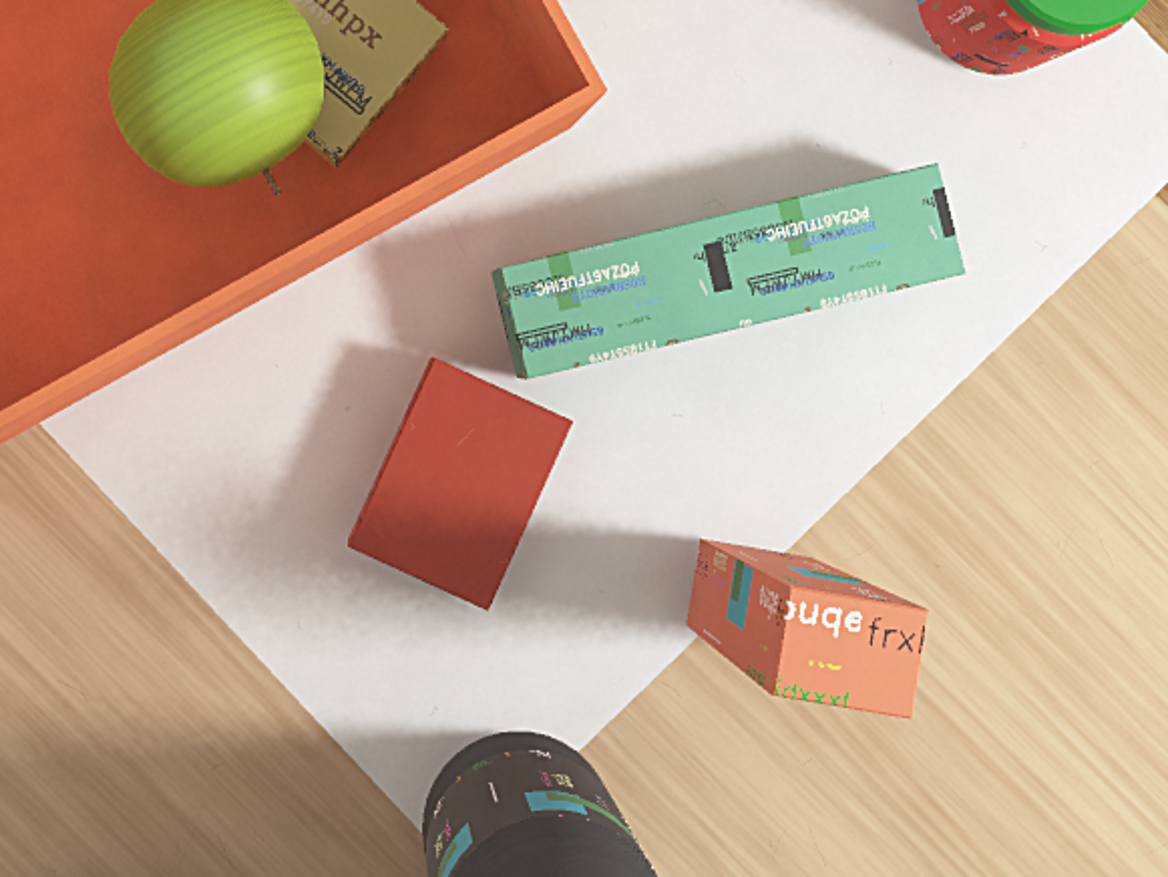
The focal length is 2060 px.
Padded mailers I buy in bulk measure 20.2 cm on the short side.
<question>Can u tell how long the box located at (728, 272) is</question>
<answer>17.5 cm.</answer>
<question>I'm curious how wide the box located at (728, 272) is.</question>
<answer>4.3 cm.</answer>
